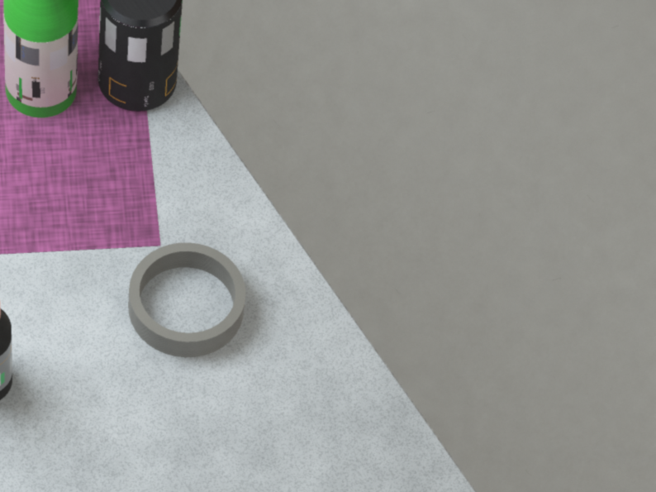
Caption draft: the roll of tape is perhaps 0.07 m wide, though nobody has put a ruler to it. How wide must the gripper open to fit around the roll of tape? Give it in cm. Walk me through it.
Distance from the camera ≈ 212.1 cm
Opposite edges: (129, 293), (244, 306)
Apparent size = √((244 - 129)² + (306 - 293)²) = 116 px
Focal length ≈ 2690 px
Real size = distance from the camera · apparent size / focal length = 212.1 · 116 / 2690 = 9.1 cm
